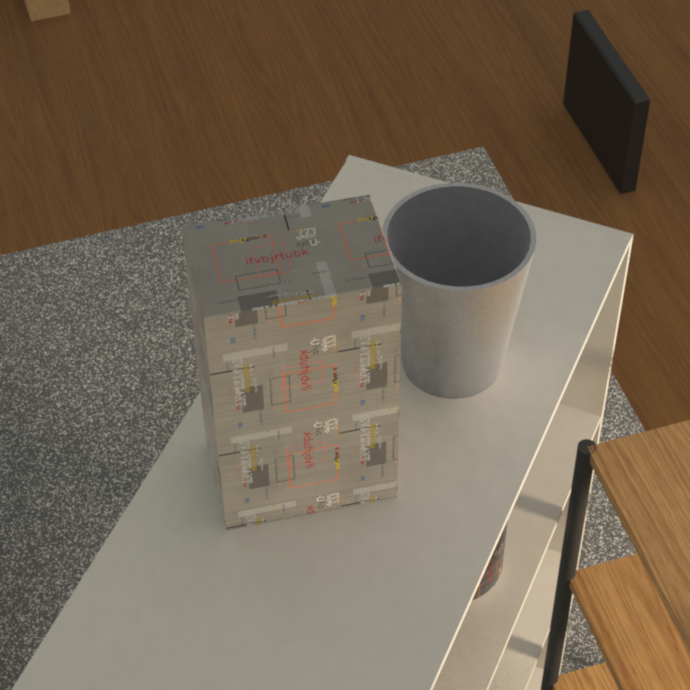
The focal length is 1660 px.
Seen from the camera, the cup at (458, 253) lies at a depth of 97.4 centimetres.
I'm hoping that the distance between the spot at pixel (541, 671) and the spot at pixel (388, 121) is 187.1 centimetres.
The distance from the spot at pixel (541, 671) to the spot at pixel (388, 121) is 190.7 centimetres.
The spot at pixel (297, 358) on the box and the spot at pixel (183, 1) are 278.4 centimetres apart.
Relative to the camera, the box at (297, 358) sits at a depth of 82.1 centimetres.
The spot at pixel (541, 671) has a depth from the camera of 146.3 centimetres.
